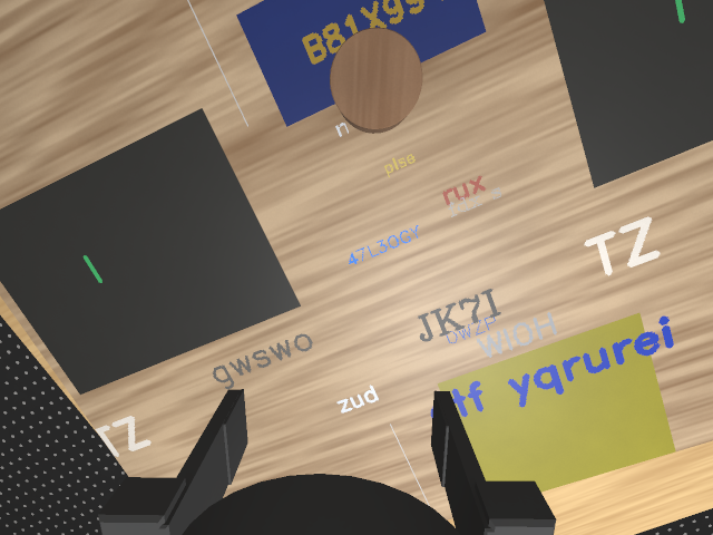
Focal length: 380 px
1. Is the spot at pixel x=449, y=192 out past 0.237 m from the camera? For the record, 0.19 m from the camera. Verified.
No
